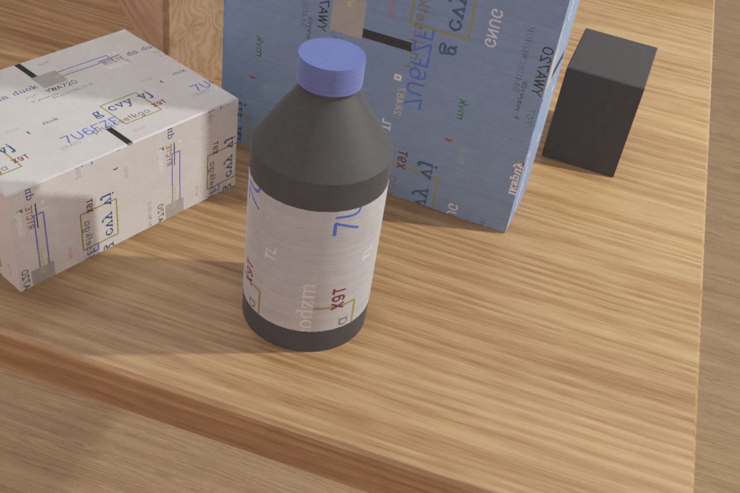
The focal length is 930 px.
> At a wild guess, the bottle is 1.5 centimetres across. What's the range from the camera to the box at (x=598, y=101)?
The box at (x=598, y=101) sits 61.7 centimetres from the camera.
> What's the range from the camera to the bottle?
The bottle has a depth from the camera of 42.1 centimetres.
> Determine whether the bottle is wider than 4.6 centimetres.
Yep.
